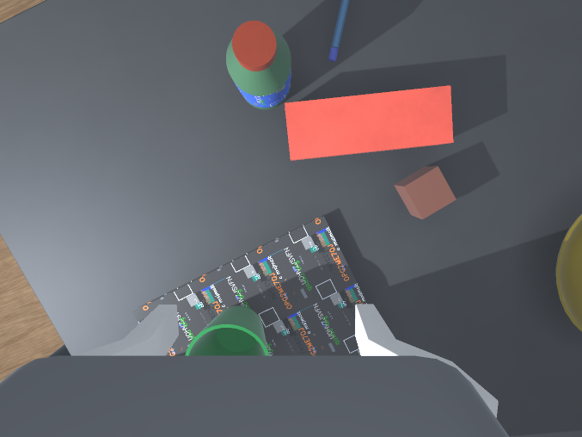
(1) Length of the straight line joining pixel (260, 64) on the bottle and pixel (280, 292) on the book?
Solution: 22.9 cm
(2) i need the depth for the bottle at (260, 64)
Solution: 27.3 cm
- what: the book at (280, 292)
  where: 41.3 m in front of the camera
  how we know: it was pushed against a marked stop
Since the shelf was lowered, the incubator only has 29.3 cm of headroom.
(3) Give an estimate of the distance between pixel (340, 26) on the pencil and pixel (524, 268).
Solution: 31.8 cm
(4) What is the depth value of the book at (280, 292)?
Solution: That 41.3 m doesn't fit this picture. I'd estimate 41.3 cm.
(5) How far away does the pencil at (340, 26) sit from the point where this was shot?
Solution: 38.7 cm
